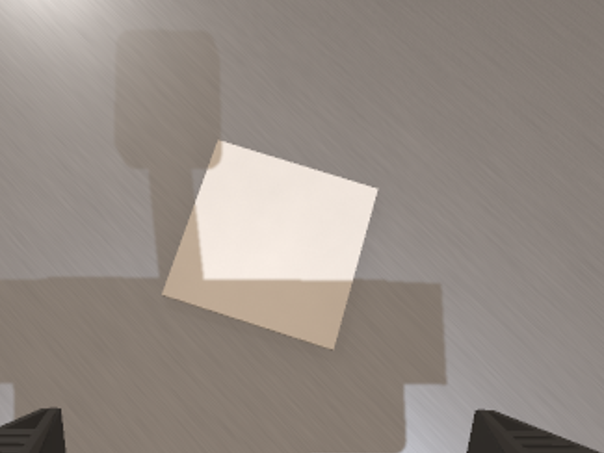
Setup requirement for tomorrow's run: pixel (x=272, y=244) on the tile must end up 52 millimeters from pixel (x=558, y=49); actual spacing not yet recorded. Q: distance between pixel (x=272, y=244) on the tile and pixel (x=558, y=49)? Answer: approx. 192 millimeters
